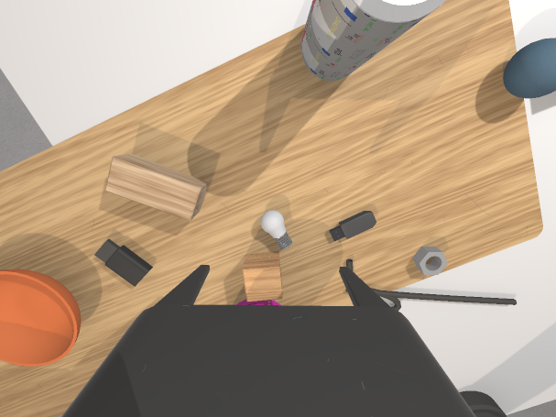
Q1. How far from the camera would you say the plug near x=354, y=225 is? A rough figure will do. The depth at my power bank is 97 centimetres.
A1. Around 26 centimetres.

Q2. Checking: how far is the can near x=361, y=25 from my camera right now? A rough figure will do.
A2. Around 11 centimetres.

